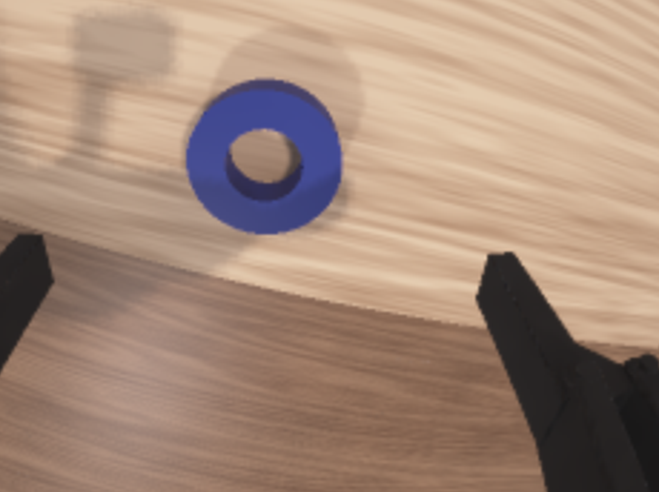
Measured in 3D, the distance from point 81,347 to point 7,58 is 6.8 inches.
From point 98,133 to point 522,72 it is 7.6 inches.
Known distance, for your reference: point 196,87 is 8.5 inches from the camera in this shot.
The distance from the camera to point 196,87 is 8.5 inches.
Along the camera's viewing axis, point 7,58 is 7.9 inches out.
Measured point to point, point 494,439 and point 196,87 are 13 inches apart.
